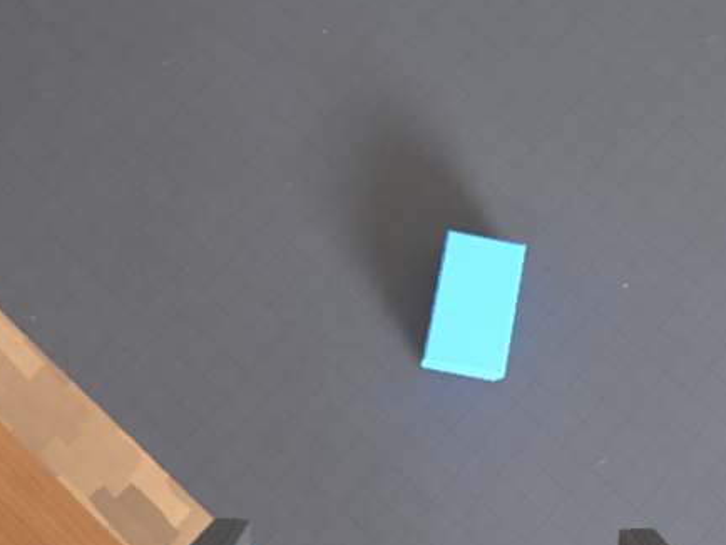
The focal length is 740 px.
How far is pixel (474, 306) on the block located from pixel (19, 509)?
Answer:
approx. 89.4 cm
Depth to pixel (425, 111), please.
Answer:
approx. 45.9 cm
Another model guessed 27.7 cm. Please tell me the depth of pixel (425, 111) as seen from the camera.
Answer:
approx. 45.9 cm
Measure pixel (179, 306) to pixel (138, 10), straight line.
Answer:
approx. 19.6 cm
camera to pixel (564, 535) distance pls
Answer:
approx. 40.8 cm
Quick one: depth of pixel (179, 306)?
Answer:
approx. 44.5 cm
